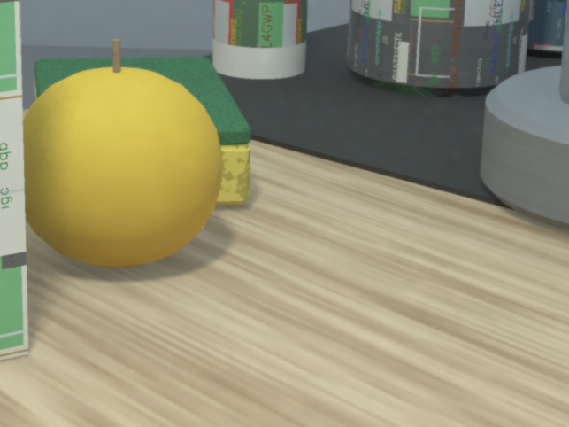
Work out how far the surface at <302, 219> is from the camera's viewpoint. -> 20.3 inches.
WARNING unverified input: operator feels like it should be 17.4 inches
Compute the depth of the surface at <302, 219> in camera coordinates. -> 20.3 inches.
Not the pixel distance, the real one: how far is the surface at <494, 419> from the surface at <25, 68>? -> 129.9 inches.
